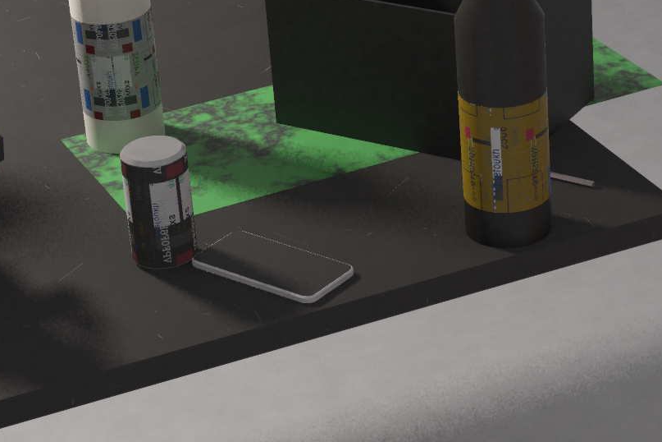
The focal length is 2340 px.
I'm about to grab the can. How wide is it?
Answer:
0.06 metres
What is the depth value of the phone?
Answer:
2.31 metres
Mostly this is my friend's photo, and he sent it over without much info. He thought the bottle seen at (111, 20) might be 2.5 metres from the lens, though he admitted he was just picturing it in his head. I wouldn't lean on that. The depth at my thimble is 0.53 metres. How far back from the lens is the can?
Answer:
2.3 metres
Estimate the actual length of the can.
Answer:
0.13 metres
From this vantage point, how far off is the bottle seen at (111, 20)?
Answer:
2.52 metres
